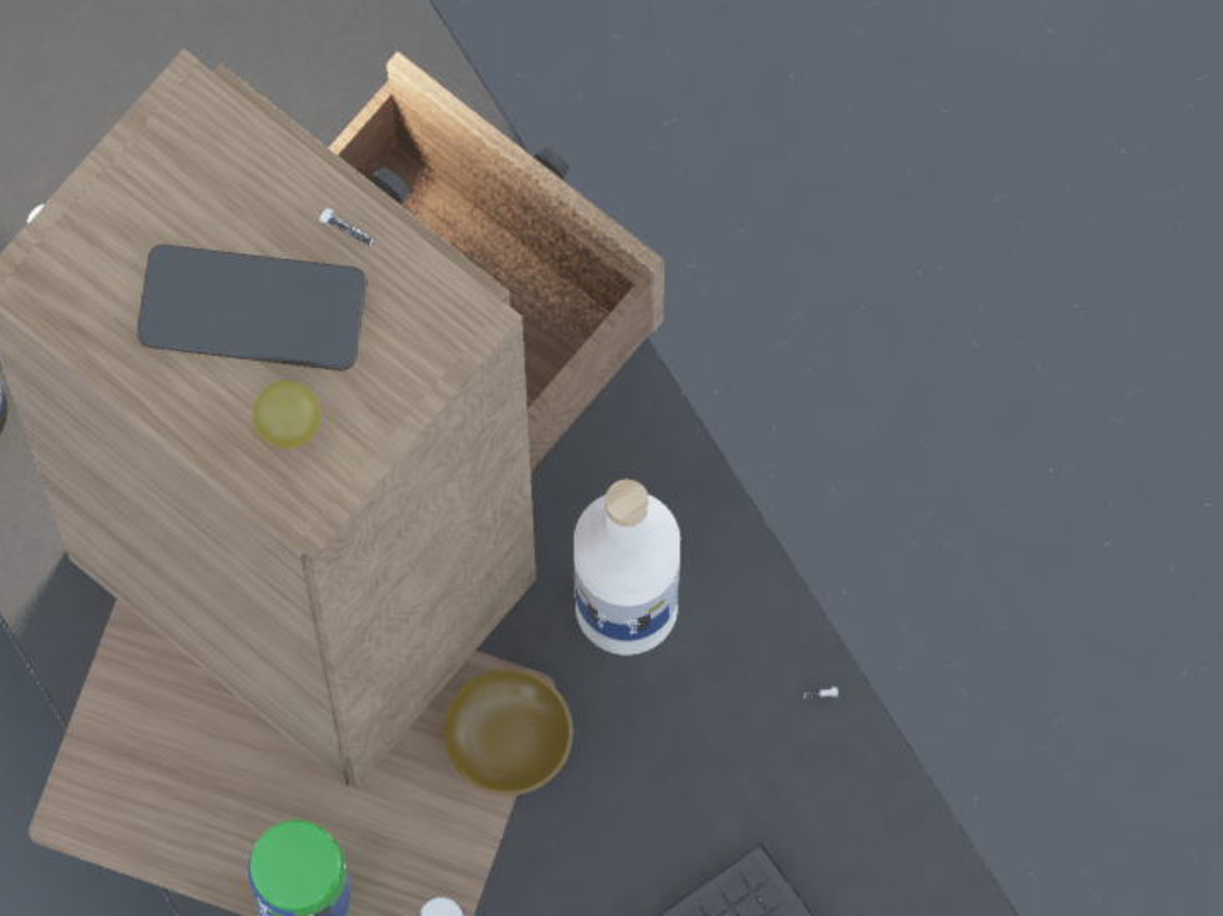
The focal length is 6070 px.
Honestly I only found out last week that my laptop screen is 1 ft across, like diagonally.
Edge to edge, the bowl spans 0.3 ft.
